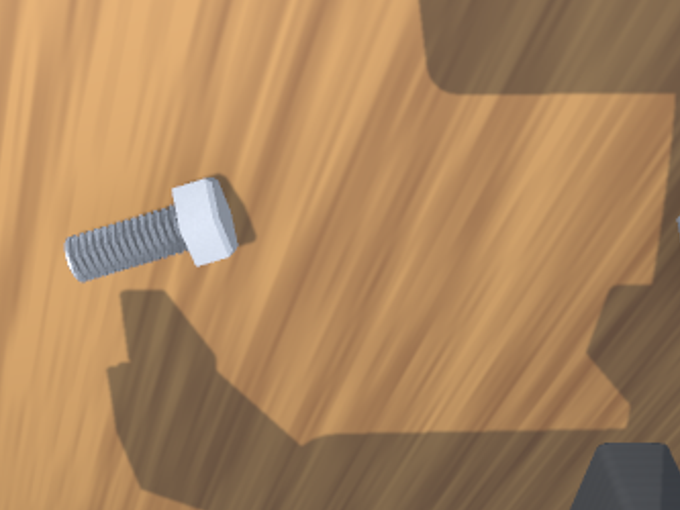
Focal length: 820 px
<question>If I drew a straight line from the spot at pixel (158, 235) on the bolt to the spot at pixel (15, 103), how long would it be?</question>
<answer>0.043 metres</answer>
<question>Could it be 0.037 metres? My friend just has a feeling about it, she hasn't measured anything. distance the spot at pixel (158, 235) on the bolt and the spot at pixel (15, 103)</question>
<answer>0.043 metres</answer>
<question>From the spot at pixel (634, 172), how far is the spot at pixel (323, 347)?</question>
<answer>0.092 metres</answer>
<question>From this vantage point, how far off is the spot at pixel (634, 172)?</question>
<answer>0.212 metres</answer>
